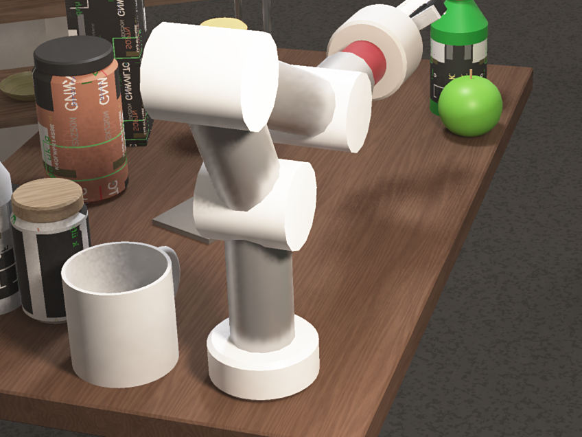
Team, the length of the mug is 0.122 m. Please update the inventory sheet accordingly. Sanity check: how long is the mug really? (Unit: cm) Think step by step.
True span ≈ 12.2 cm (from the question)
So the length is 12.2 cm.
